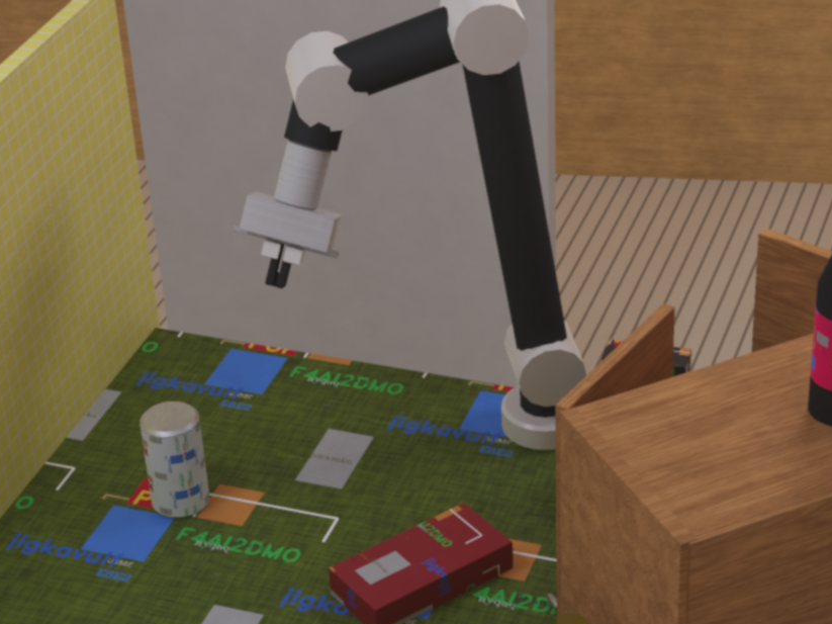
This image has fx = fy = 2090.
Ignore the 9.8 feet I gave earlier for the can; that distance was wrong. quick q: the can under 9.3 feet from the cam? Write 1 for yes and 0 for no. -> 1
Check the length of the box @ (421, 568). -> 0.6 feet
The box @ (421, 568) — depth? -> 7.3 feet
